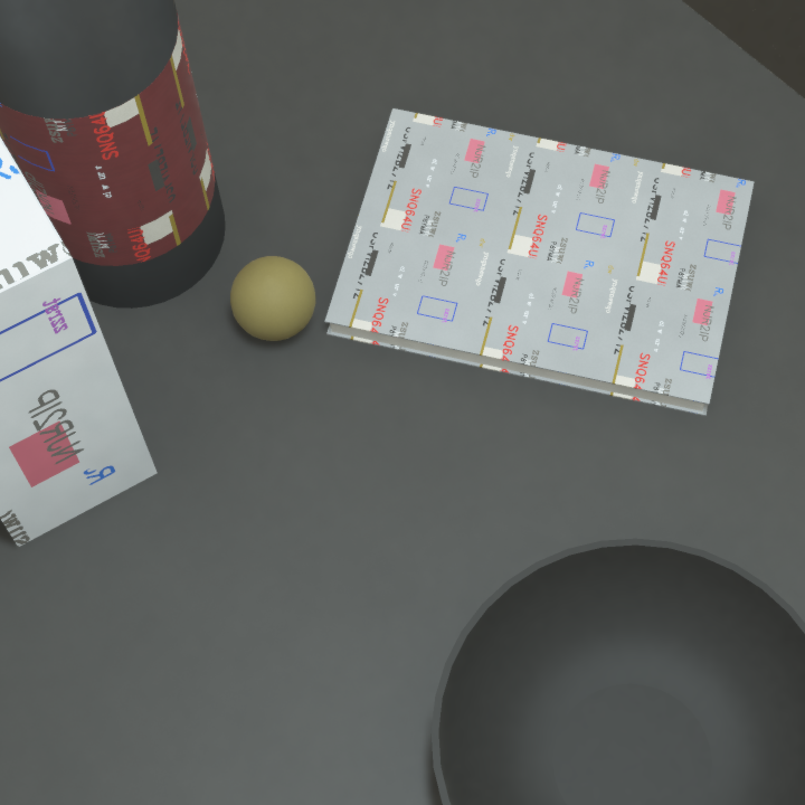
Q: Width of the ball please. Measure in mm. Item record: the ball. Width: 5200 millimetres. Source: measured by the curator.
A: It looks closer to 38 millimetres, so I'd double-check that 5200 millimetres.
